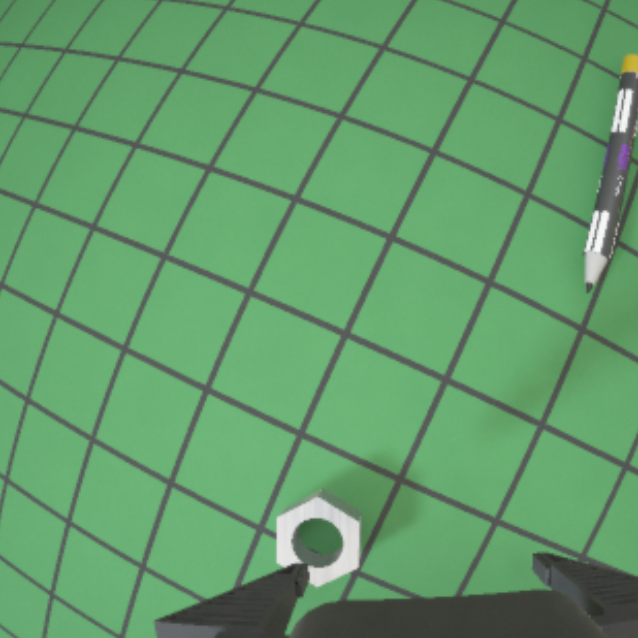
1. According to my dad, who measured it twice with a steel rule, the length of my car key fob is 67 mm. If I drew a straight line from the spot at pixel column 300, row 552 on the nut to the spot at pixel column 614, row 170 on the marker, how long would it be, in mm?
About 209 mm, straight-line.
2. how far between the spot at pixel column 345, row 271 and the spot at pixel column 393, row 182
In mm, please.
I get 44 mm.
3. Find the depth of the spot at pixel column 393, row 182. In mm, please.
About 212 mm.
